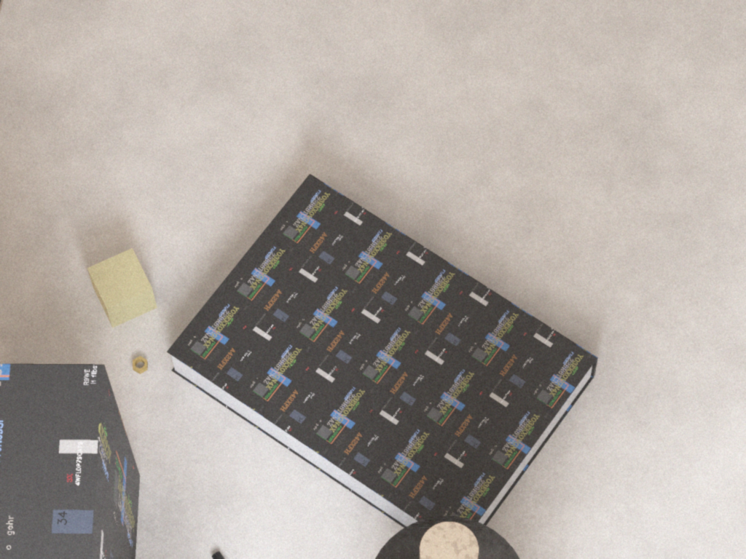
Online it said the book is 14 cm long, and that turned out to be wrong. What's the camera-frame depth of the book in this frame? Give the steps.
Physical size: about 23.4 cm
Edges: (237, 264), (531, 463)
Size in pixels = sqrt((531 - 237)^2 + (463 - 264)^2) = 355 px
Focal length: about 2430 px
Distance = focal length * physical size / size in pixels = 2430 * 23.4 / 355 = 160.2 cm
